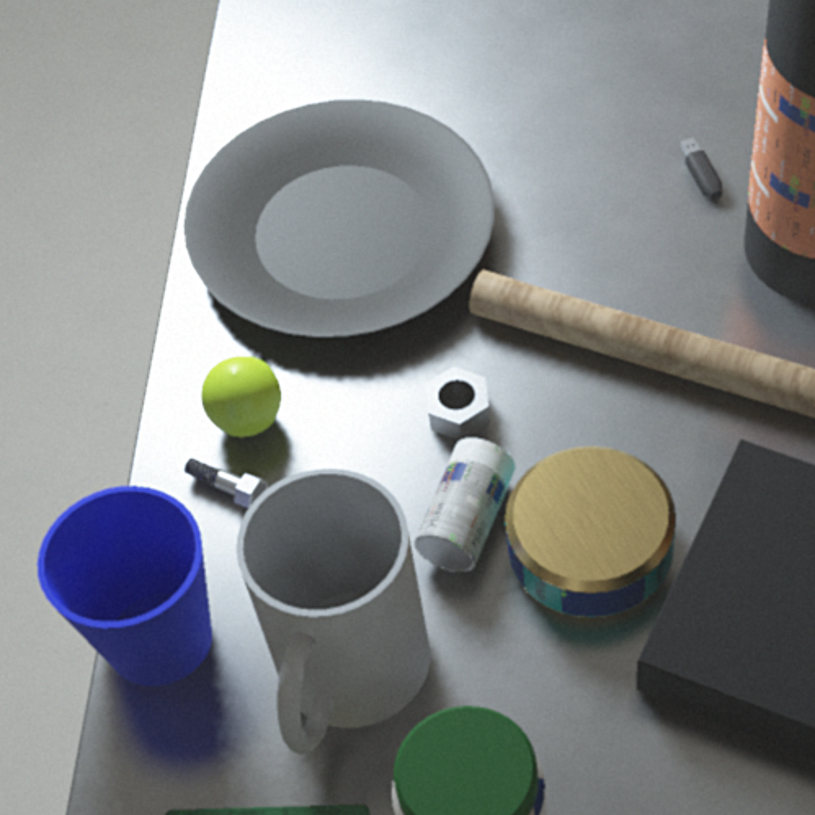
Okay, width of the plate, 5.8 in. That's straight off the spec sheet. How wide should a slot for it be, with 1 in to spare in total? 6.8 in
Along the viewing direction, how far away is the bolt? 29.7 in
